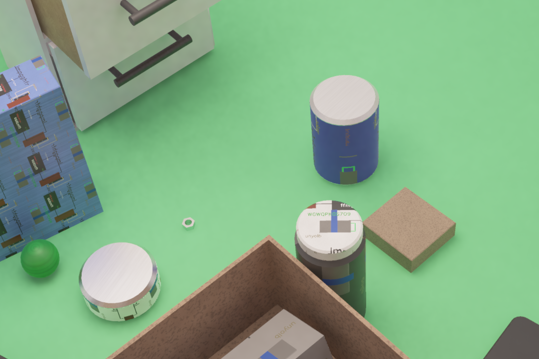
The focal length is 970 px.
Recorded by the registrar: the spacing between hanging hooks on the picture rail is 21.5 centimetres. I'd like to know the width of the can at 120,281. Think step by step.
Depth ≈ 102.9 cm
Edge pixels: (84, 296), (156, 266)
Size in the image = sqrt((156 - 84)^2 + (296 - 266)^2) = 78 px
True size = depth * size in the image / focal length = 102.9 * 78 / 970 = 8.3 cm
